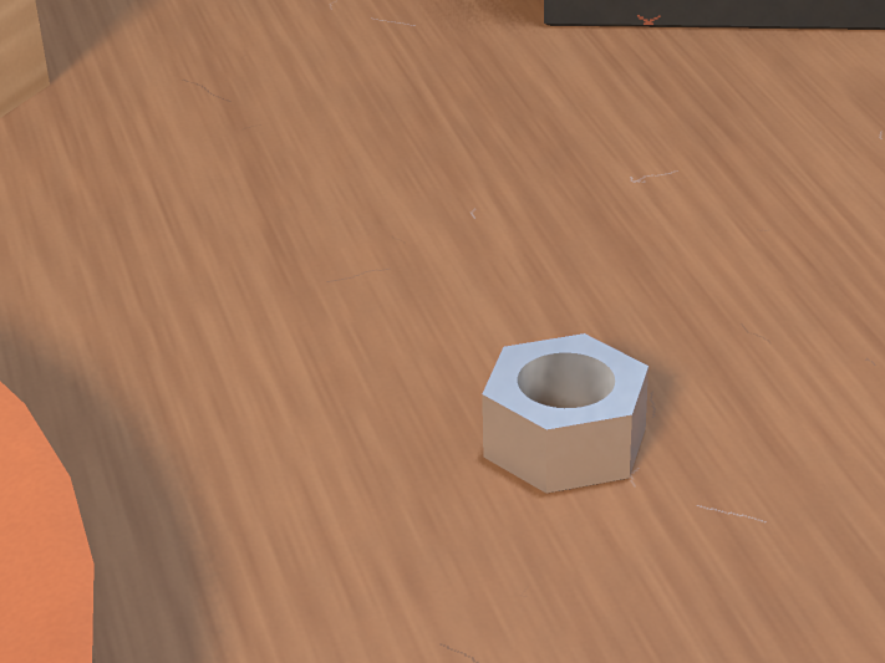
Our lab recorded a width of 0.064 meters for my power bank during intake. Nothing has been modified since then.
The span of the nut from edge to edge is 0.02 meters.
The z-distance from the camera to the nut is 0.234 meters.
